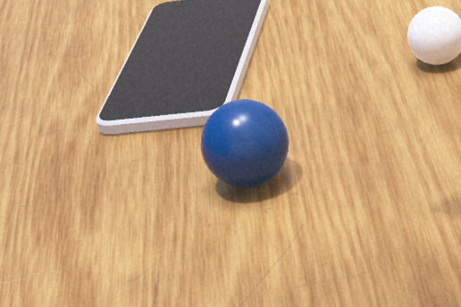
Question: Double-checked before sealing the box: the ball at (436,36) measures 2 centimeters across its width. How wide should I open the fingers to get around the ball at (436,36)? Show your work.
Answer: Real size = 2.0 cm (your figure)
So the width is 2.0 cm.
